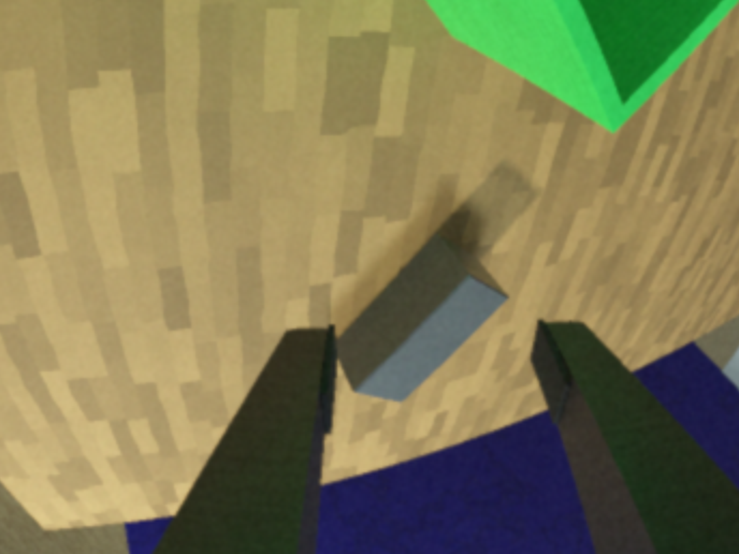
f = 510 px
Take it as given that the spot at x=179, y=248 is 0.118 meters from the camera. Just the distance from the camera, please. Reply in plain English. That's 0.118 meters.
